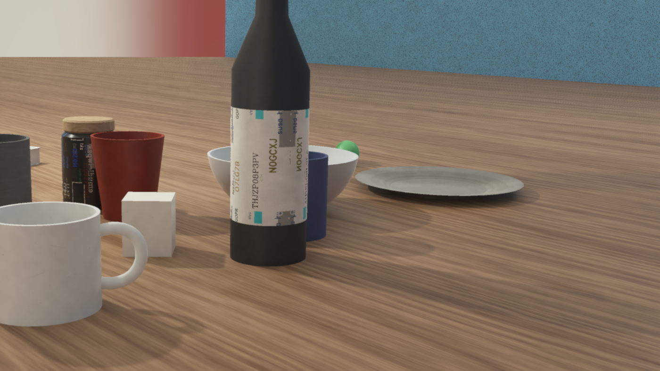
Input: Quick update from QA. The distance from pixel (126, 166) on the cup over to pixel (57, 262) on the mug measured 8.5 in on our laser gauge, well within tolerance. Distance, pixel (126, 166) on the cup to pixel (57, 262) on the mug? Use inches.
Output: 8.5 in
